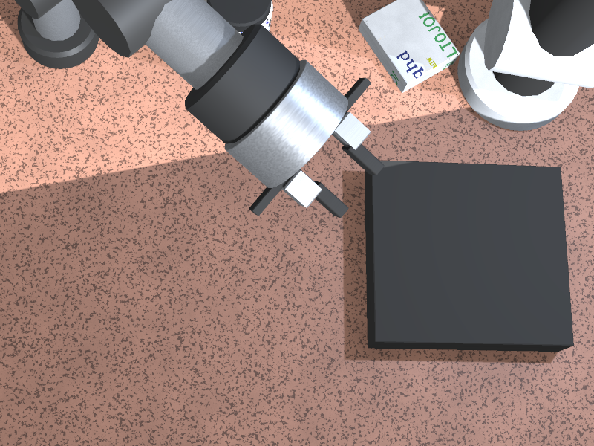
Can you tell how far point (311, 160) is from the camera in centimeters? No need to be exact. Approximately 103cm.
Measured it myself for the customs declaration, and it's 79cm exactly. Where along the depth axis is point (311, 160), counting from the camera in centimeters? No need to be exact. The depth is 79cm.
